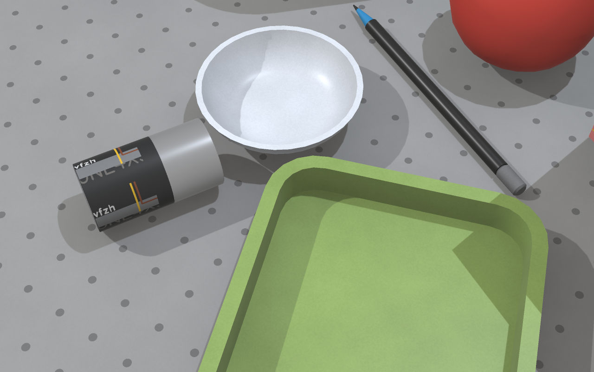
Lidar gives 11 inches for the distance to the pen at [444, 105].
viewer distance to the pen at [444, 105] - 11 inches
